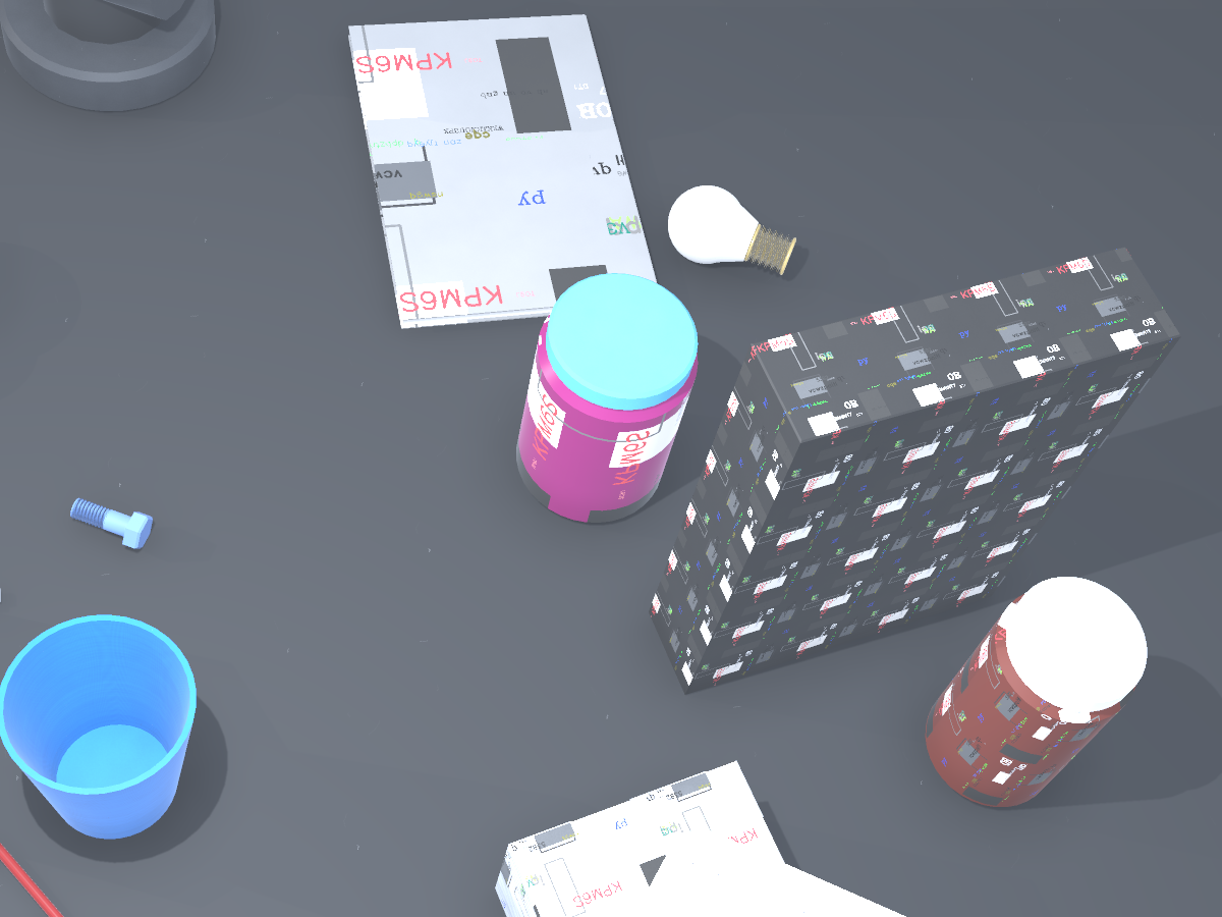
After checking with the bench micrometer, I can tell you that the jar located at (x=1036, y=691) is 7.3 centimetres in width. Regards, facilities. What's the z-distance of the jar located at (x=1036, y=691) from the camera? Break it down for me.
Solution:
Real span ~ 7.3 cm, as given
Edges: (982, 640), (1087, 743)
Span in pixels = sqrt((1087 - 982)**2 + (743 - 640)**2) = 147 px
Focal length ~ 1840 px
Depth = focal length * real span / span in pixels = 1840 * 7.3 / 147 = 91.4 cm
